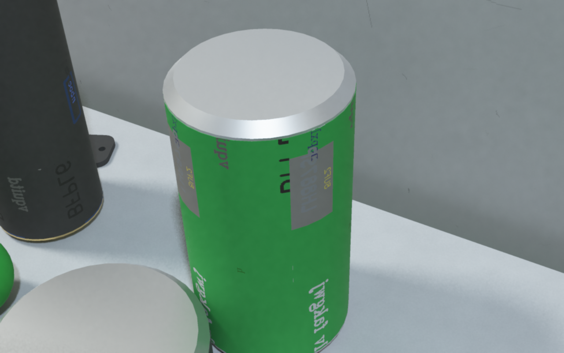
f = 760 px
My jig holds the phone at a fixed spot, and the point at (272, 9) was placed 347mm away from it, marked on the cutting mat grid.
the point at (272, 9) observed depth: 347mm
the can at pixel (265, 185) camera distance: 234mm
